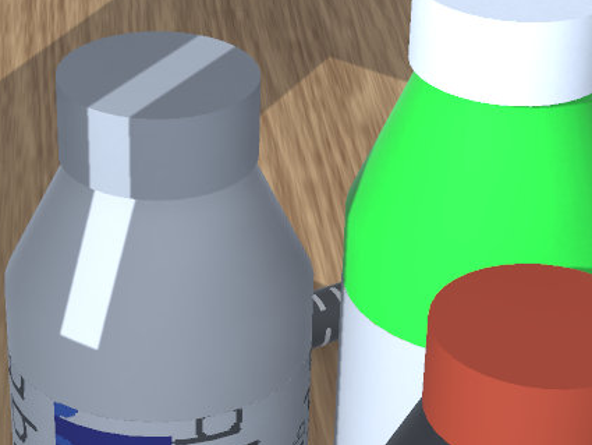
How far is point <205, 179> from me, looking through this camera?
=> 10.7 in.
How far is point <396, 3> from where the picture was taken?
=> 23 in.
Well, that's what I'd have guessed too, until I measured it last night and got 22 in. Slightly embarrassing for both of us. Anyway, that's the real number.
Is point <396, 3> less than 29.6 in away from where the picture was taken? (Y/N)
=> Y.
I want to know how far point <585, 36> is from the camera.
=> 10 in.
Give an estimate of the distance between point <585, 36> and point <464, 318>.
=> 1.8 in.
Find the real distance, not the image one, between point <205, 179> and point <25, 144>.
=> 8.8 in.
